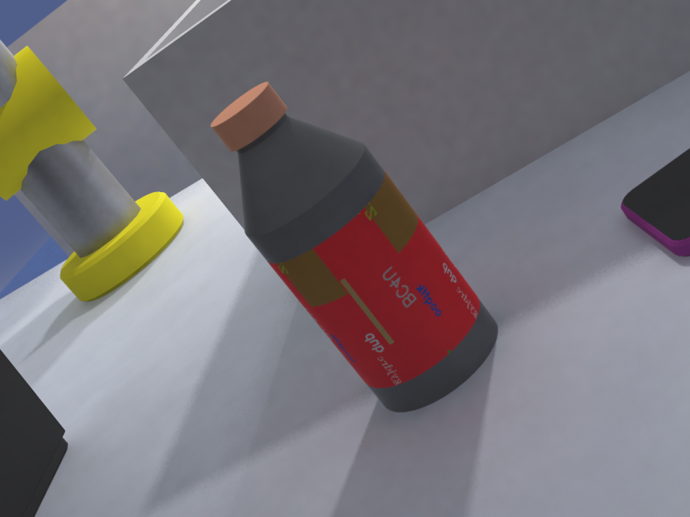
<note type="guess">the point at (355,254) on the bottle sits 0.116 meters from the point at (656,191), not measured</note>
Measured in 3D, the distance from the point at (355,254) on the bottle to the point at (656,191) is 0.14 meters.
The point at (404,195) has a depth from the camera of 0.653 meters.
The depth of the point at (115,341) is 0.881 meters.
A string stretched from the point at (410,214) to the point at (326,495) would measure 0.124 meters.
